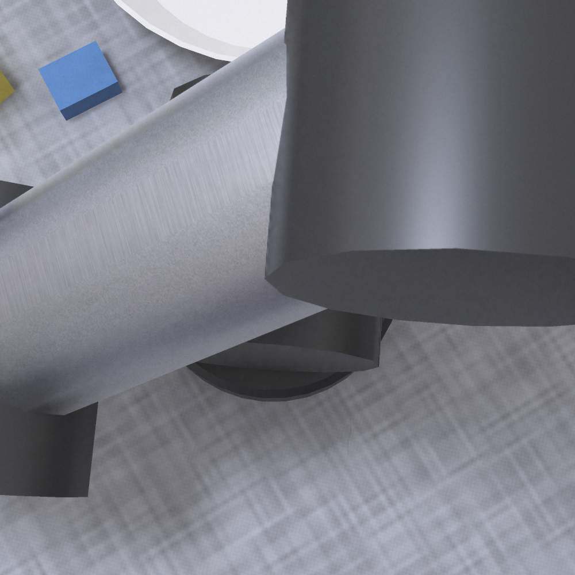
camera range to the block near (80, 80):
57 centimetres.
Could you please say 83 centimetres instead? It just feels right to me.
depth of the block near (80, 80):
57 centimetres.
